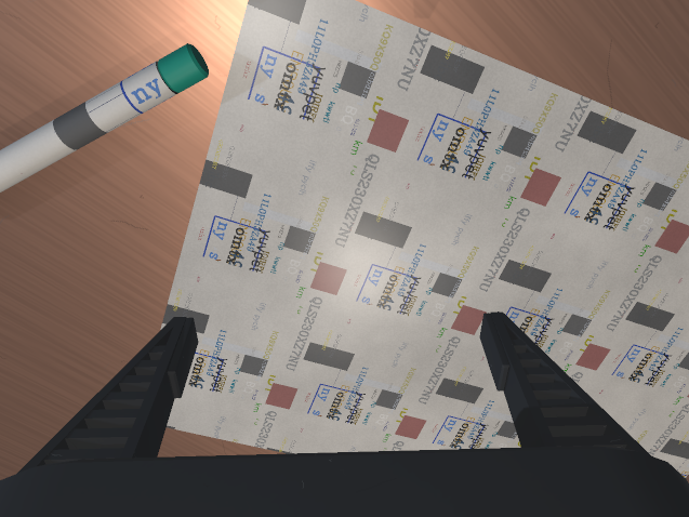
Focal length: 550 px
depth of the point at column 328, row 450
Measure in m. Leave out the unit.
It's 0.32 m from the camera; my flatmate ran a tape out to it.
0.32
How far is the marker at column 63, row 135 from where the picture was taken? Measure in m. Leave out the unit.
0.22
